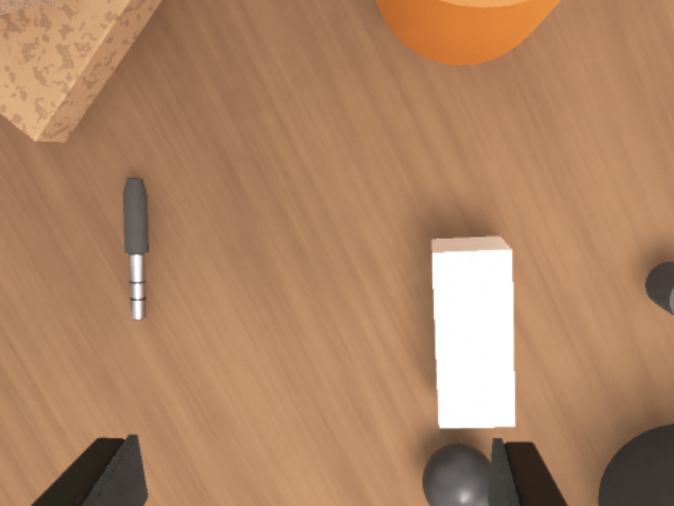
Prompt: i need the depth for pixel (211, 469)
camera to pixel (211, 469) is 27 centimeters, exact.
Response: 27 centimeters

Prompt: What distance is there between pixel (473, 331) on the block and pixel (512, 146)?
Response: 7.4 centimeters

